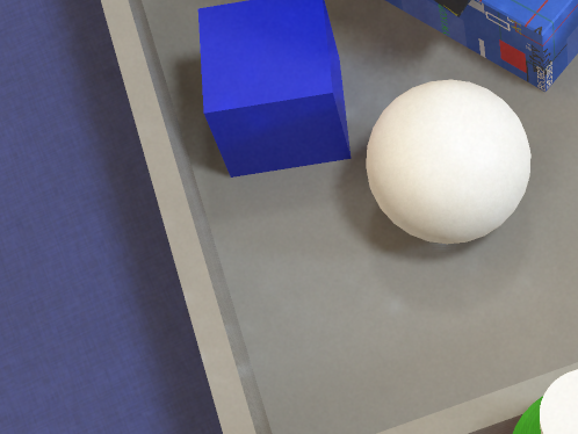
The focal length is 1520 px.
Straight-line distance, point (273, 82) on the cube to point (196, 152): 0.07 meters.
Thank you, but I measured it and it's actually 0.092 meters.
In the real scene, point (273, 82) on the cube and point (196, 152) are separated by 0.092 meters, point to point.
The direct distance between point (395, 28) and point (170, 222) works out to 0.225 meters.
